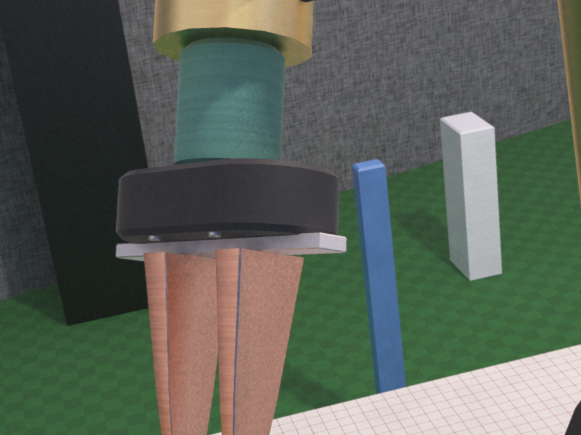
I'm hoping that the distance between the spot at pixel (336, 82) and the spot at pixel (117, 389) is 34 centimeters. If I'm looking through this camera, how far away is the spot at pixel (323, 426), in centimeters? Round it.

97

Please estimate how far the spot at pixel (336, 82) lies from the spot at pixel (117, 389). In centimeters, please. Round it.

120

